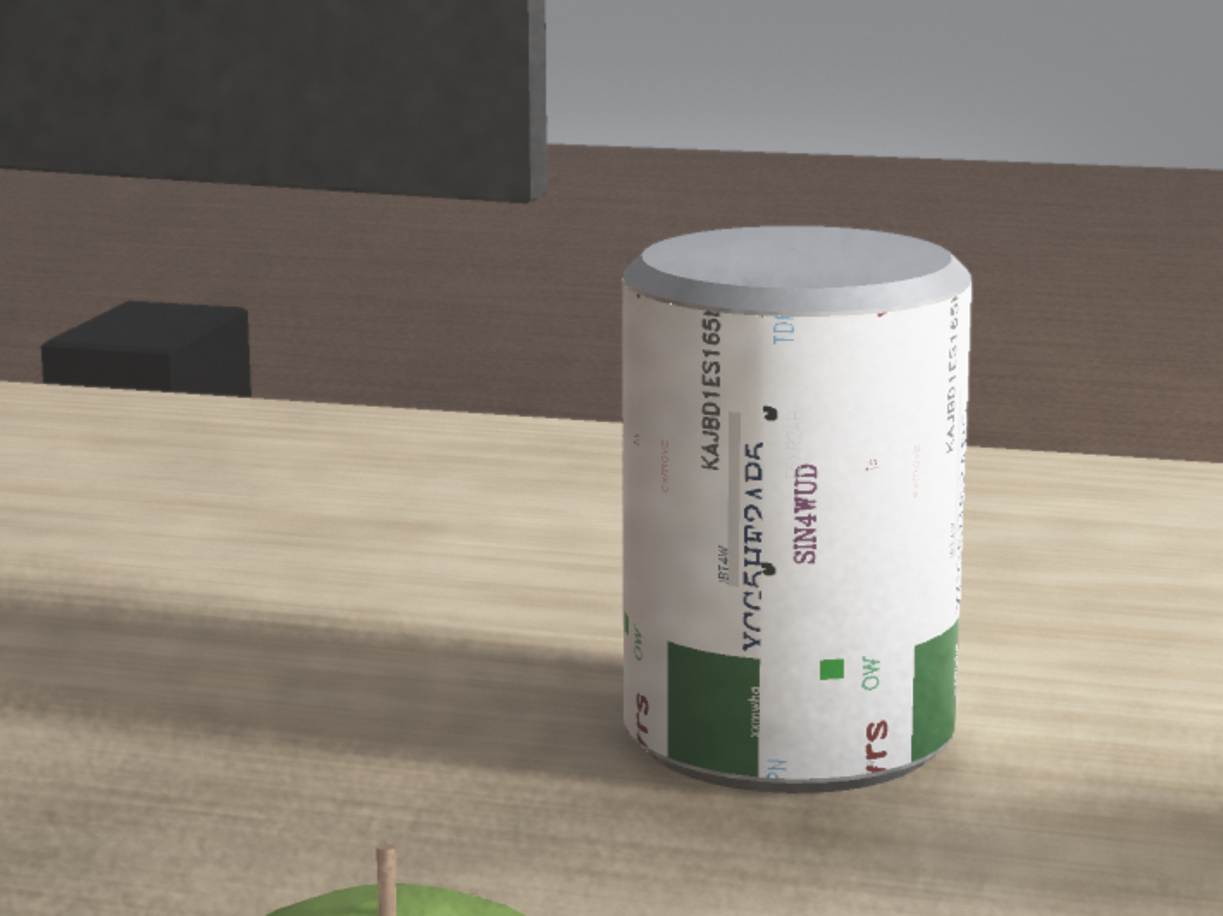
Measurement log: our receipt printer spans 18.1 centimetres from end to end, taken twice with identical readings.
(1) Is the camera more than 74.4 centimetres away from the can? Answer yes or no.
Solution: no
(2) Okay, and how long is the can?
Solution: approximately 12.5 centimetres
